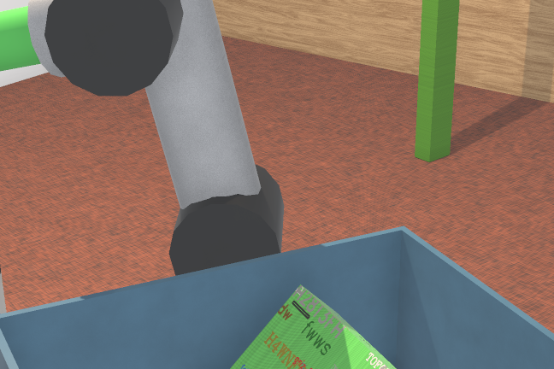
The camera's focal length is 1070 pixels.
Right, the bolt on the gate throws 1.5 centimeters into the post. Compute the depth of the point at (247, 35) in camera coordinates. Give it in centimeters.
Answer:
473.7 centimeters
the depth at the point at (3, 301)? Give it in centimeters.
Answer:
98.7 centimeters
